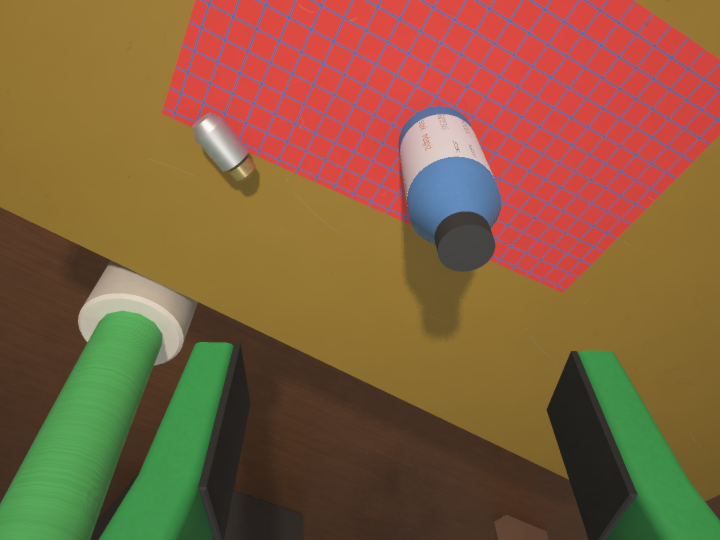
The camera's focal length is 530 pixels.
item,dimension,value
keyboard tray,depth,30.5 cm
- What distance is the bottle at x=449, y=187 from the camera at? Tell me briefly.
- Maybe 28.5 cm.
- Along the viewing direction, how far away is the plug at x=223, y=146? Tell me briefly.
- Close to 35.4 cm.
